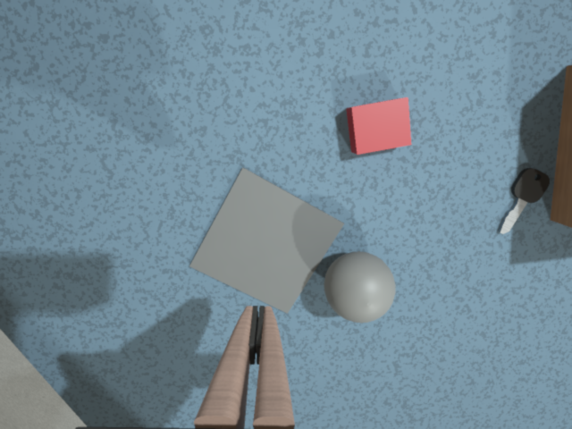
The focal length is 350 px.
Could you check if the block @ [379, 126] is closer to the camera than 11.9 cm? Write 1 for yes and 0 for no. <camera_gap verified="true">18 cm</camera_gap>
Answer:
0
